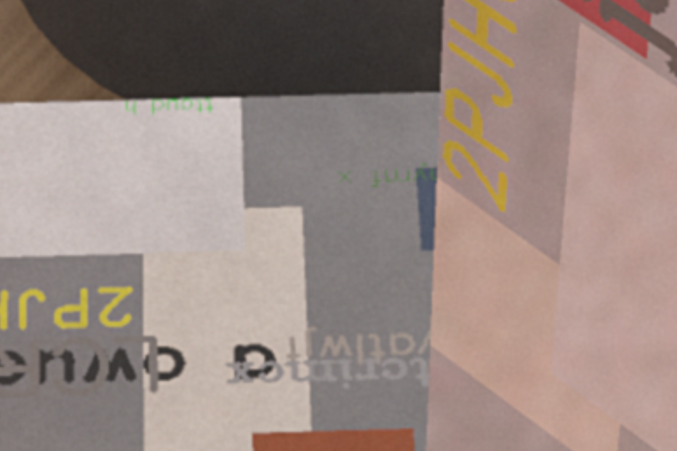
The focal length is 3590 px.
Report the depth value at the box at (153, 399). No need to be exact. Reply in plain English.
Around 42 centimeters.
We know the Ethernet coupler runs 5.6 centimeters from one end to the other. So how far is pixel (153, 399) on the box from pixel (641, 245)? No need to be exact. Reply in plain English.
I get 19 centimeters.
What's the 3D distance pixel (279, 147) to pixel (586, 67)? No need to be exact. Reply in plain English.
The distance is about 22 centimeters.
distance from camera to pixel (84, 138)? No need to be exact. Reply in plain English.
Depth: 45 centimeters.
